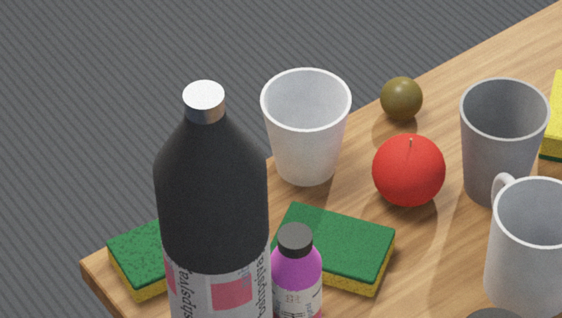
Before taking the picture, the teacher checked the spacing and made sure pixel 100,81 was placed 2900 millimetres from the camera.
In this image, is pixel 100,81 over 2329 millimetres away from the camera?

Yes

